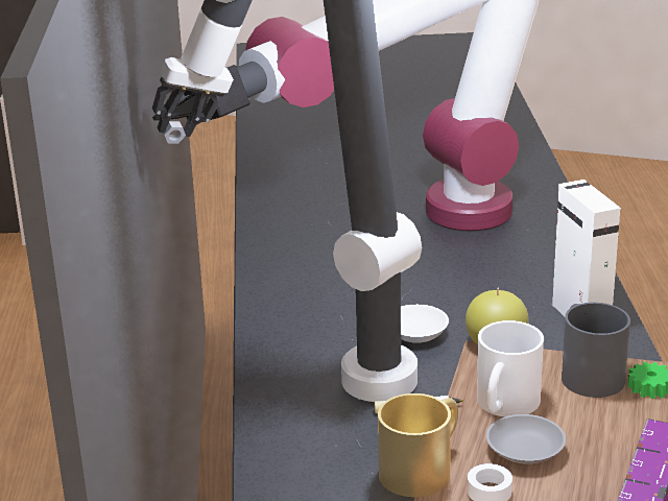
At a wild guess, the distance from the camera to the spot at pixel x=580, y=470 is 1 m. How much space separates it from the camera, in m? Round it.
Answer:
1.5 m.
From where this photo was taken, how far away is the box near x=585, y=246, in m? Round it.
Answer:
1.7 m.
